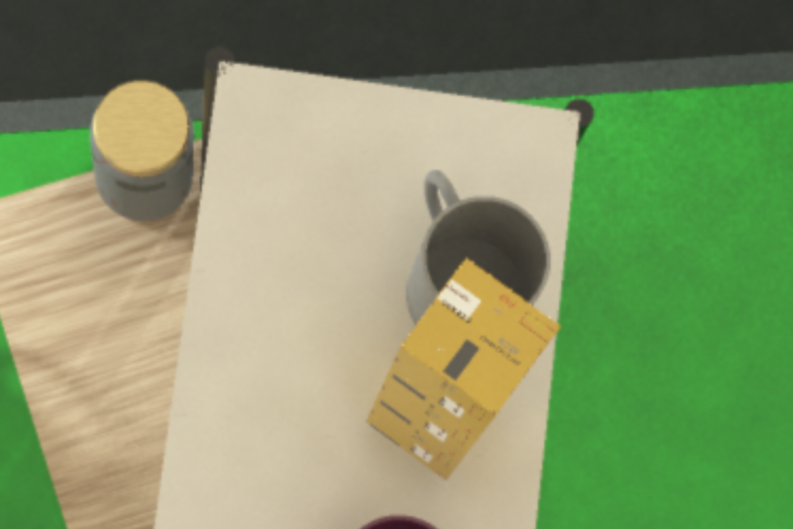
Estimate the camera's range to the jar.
Maybe 160.8 cm.
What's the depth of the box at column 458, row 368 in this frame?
I'd say 118.3 cm.
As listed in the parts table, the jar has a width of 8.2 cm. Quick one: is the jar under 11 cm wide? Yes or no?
Yes
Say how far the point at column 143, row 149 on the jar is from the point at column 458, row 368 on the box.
Straight line: 52.3 cm.
